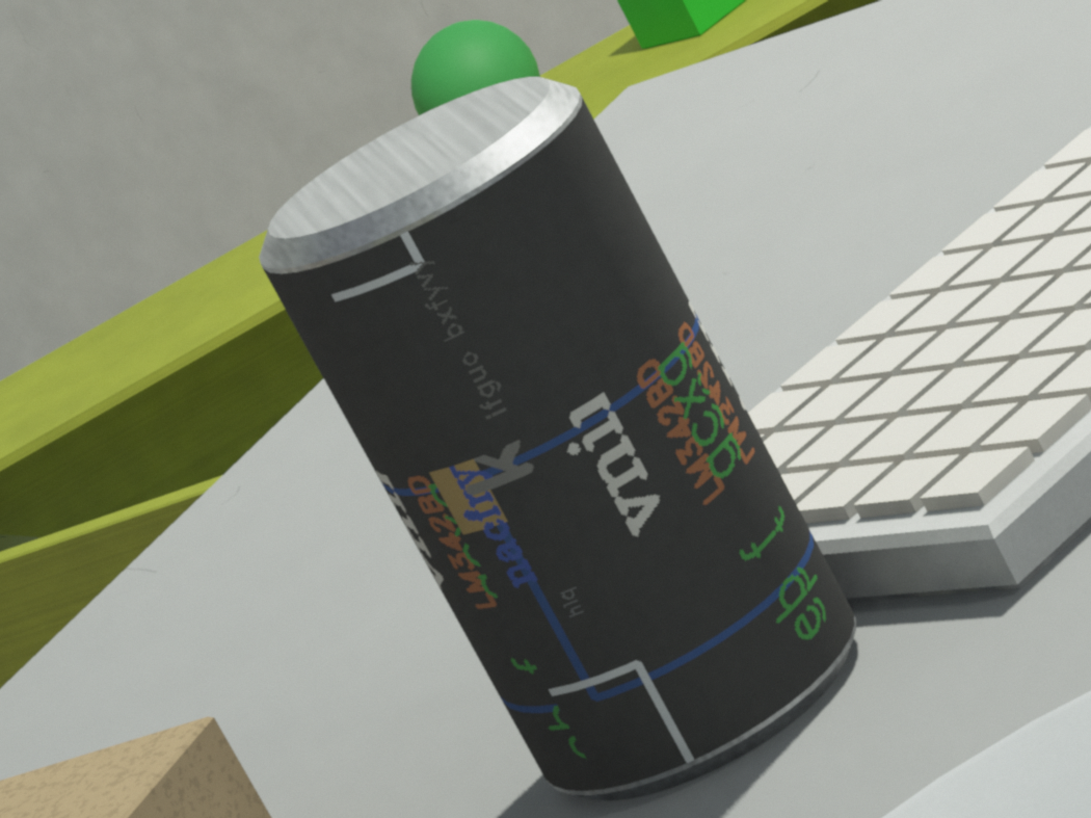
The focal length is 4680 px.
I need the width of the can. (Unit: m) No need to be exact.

0.07 metres.

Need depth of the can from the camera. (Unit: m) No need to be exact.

0.84 metres.

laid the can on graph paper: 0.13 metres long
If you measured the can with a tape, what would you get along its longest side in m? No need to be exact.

0.13 metres.

